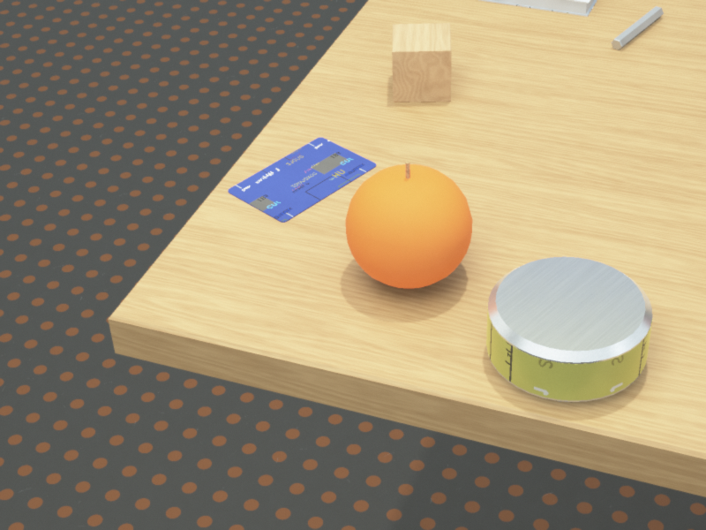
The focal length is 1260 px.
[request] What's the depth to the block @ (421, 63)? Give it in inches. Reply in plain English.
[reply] The block @ (421, 63) is at a depth of 34.2 inches.
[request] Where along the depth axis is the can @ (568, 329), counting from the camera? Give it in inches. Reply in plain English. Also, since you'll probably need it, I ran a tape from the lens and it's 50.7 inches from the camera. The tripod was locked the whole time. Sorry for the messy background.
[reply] The range from the camera to the can @ (568, 329) is 50.7 inches.
